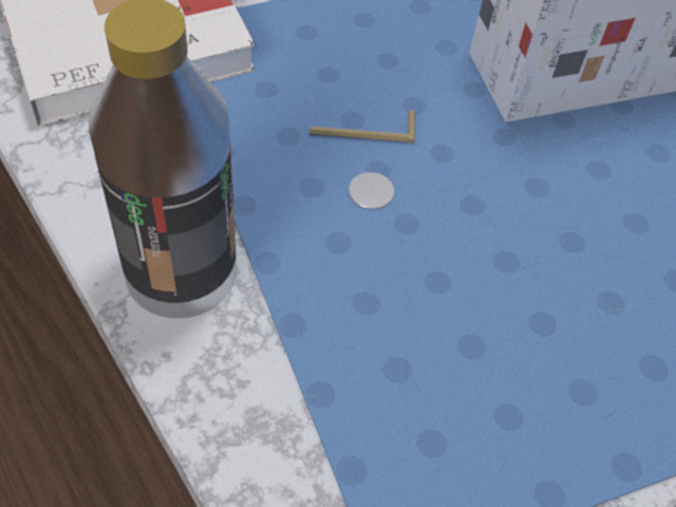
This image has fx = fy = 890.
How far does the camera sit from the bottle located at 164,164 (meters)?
roughly 0.35 m

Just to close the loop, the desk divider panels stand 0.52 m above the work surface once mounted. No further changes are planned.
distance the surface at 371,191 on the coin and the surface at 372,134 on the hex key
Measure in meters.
roughly 0.04 m

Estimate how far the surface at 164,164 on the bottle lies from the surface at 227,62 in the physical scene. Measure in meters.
roughly 0.2 m

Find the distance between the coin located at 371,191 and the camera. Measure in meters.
roughly 0.49 m

